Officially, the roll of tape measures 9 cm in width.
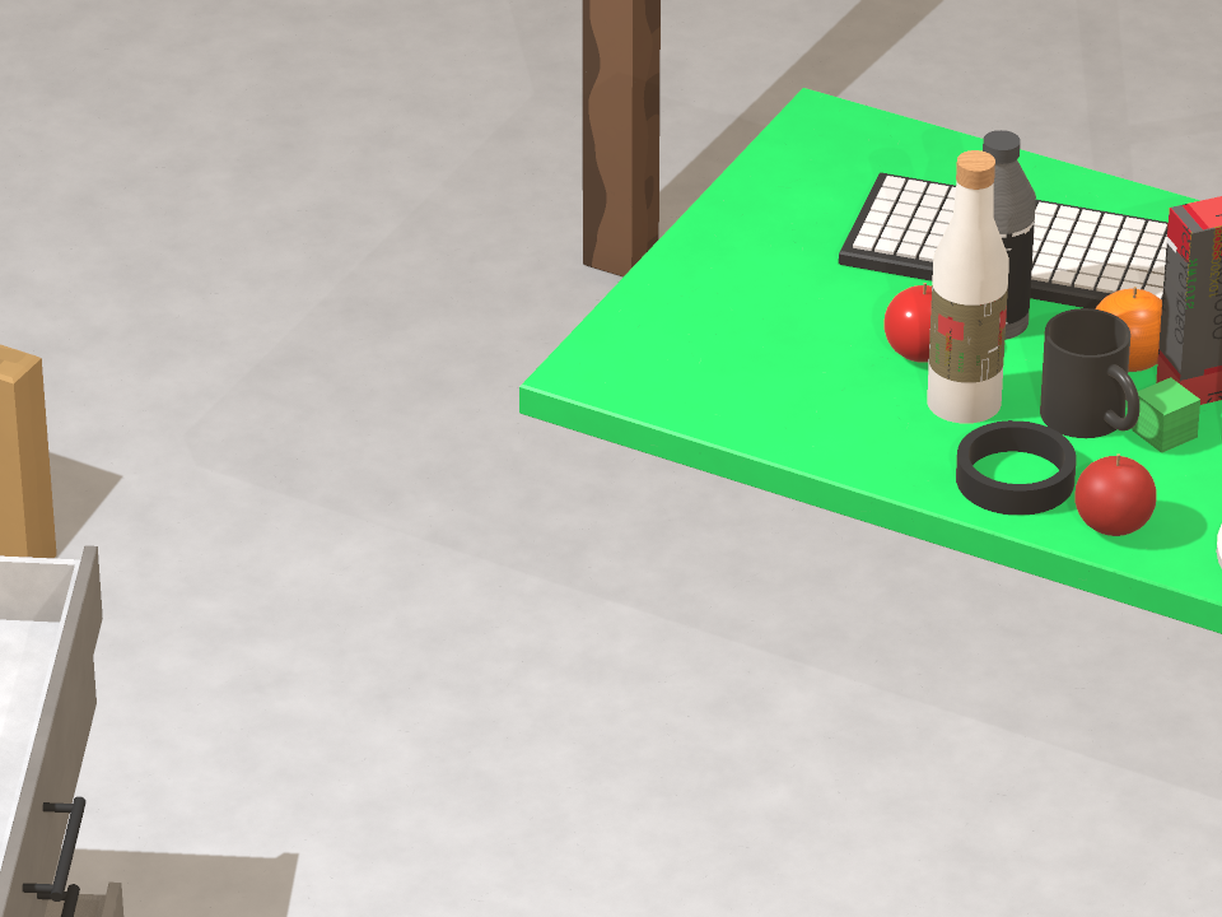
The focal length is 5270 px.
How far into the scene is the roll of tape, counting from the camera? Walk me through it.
True size ~ 9.0 cm (your figure)
Opposite edges: (956, 468), (1074, 468)
Size in pixels = 1074 - 956 = 118 px
Depth = focal length * true size / size in pixels = 5270 * 9.0 / 118 = 401.9 cm
